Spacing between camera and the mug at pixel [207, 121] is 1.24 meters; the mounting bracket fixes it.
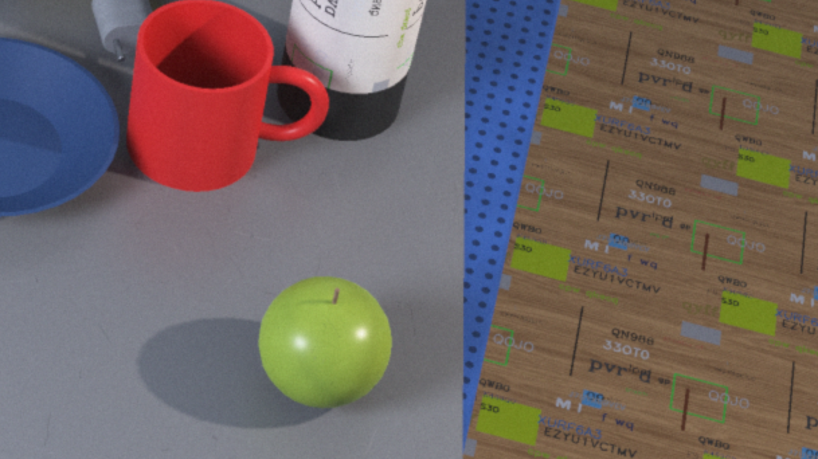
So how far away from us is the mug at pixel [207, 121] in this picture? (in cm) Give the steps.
Distance = 124.0 cm (your figure)
Answer: 124.0 cm
